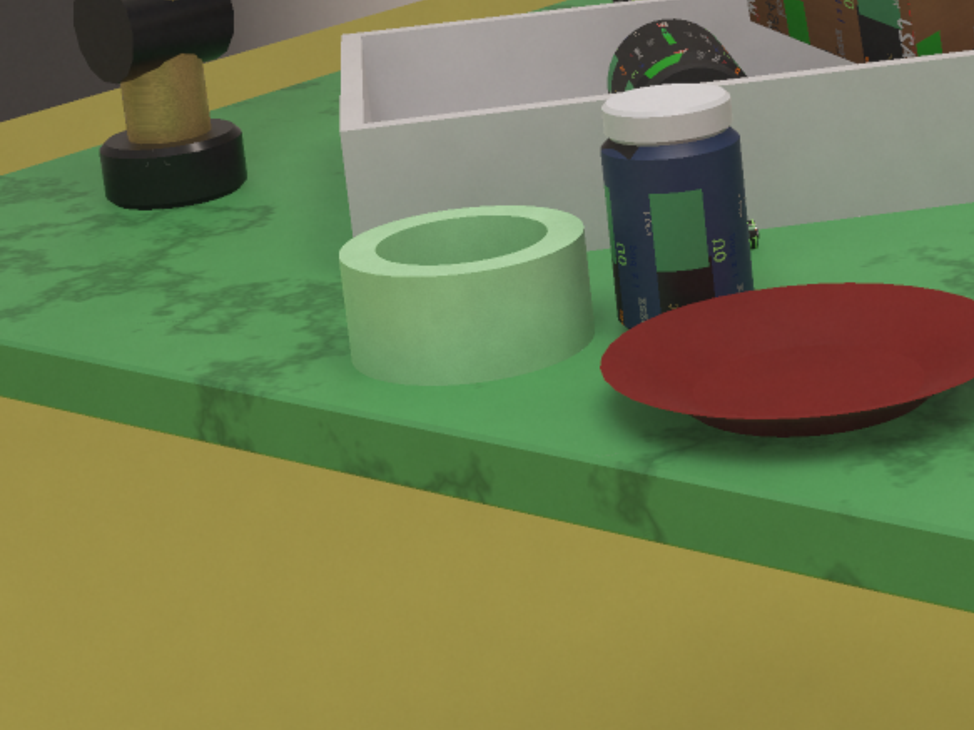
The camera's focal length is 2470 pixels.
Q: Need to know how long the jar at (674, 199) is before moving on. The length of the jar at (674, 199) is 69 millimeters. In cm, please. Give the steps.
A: Real span = 6.9 cm, as given
No estimate is needed, so the answer is 6.9 cm.
